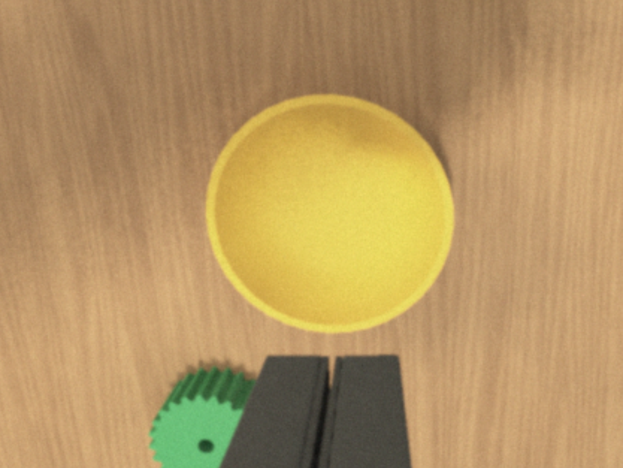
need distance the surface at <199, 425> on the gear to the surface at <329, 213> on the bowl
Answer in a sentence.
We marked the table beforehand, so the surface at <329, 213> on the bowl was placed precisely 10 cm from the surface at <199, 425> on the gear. Going straight from the surface at <199, 425> on the gear to the surface at <329, 213> on the bowl covers 10 cm.
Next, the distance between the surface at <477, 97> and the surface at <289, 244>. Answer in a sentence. Taking depth into account, the surface at <477, 97> and the surface at <289, 244> are 9.1 cm apart.
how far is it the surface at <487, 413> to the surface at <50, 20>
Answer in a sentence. The direct distance between the surface at <487, 413> and the surface at <50, 20> works out to 23.1 cm.
